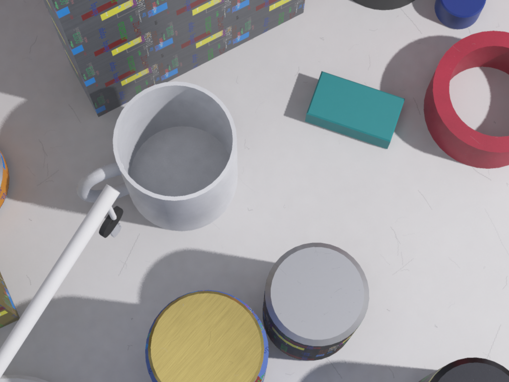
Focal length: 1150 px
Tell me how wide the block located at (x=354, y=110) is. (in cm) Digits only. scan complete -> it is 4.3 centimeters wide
4.3

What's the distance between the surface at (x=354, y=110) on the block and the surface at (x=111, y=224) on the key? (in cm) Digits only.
29.7

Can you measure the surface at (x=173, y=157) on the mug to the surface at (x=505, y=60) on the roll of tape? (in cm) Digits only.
28.3

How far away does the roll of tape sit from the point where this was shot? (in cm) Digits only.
93.8

